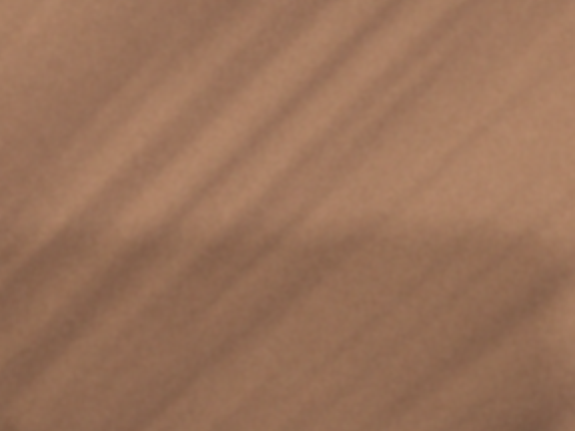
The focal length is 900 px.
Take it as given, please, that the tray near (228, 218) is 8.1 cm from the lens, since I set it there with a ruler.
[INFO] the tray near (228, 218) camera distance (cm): 8.1
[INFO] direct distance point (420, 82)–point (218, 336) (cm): 2.9
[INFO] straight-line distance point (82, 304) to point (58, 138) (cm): 1.6
